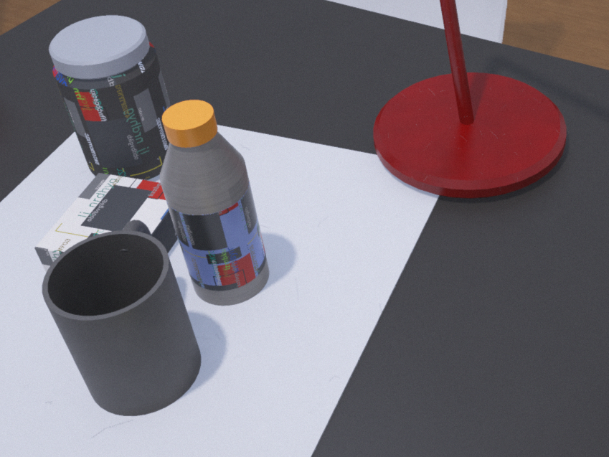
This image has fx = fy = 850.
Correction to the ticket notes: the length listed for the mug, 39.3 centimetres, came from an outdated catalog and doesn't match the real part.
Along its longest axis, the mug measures 11 centimetres.
